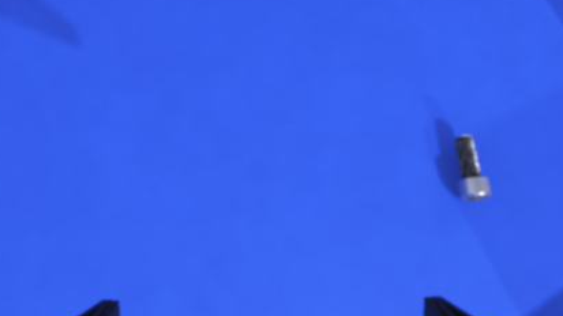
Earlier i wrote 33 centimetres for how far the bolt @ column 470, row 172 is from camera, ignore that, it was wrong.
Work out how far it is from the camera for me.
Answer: 31.4 centimetres
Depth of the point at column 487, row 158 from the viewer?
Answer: 33.7 centimetres
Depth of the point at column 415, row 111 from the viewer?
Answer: 33.6 centimetres
